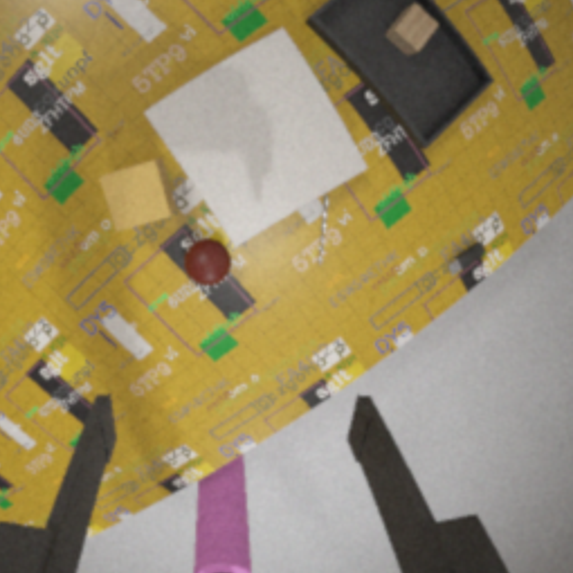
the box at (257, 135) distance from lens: 30.4 centimetres
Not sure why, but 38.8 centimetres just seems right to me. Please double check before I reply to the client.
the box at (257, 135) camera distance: 30.4 centimetres
